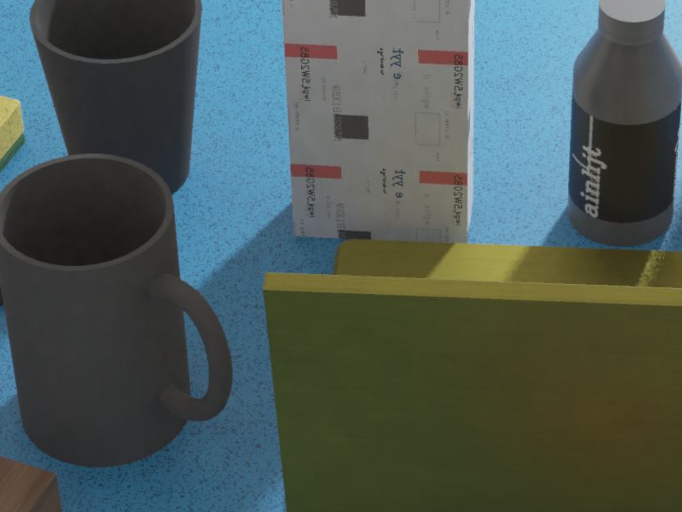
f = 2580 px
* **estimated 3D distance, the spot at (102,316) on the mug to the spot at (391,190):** 0.2 meters
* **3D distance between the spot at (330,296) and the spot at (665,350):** 0.12 meters
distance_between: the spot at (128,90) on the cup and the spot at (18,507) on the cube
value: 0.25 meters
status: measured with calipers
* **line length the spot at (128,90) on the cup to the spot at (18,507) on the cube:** 0.25 meters
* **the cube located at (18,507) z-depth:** 1.16 meters
